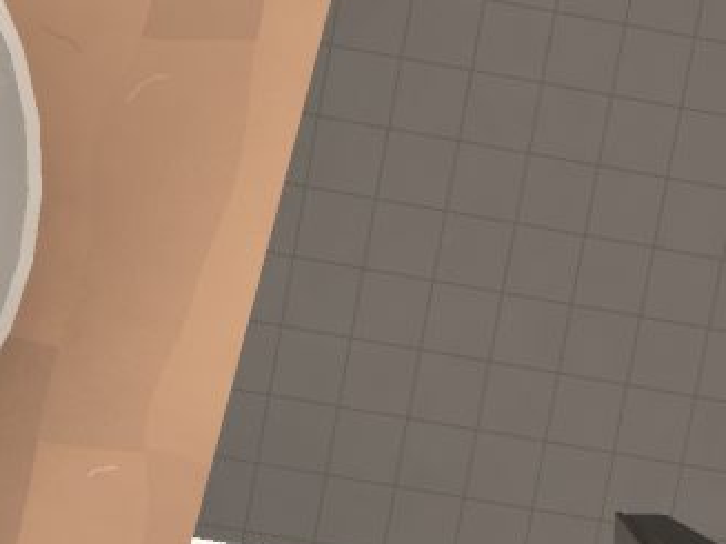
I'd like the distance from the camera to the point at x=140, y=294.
10.9 inches
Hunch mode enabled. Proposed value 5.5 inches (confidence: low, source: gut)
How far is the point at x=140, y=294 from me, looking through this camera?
10.9 inches
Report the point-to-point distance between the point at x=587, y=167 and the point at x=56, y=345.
6 inches
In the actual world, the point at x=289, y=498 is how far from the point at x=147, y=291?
2.7 inches
